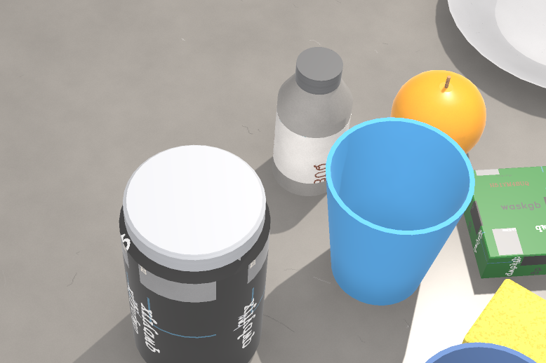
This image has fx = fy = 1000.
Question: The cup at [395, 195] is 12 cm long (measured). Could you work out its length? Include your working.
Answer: Physical size = 12.0 cm (given)
Answer: 12.0 cm
